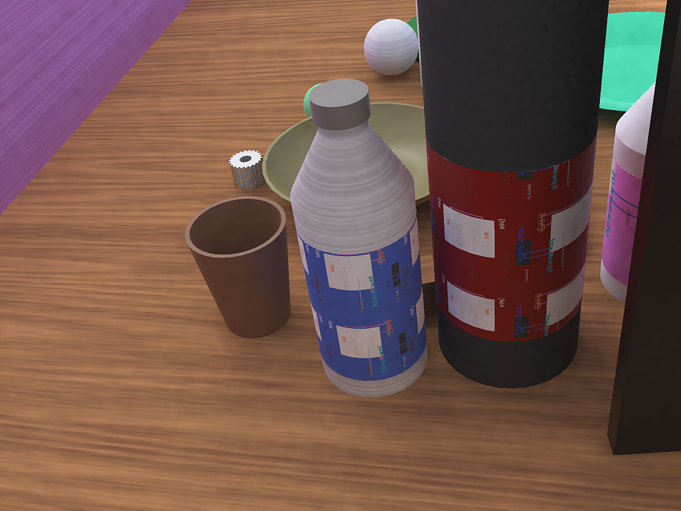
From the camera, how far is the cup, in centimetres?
48.9 cm.
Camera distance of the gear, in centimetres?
66.8 cm.
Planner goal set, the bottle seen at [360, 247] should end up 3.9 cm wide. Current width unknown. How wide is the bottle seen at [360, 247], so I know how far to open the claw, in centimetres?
6.5 cm.
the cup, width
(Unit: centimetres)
5.7 cm.
